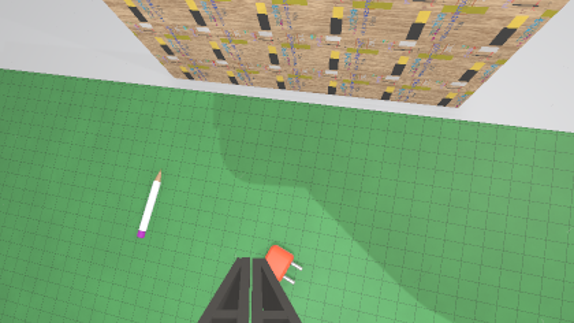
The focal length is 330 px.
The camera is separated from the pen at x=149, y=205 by 44 cm.
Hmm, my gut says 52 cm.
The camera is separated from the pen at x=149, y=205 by 44 cm.
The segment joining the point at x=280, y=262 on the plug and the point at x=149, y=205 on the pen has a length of 20 cm.
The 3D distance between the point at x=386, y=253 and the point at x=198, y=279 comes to 24 cm.
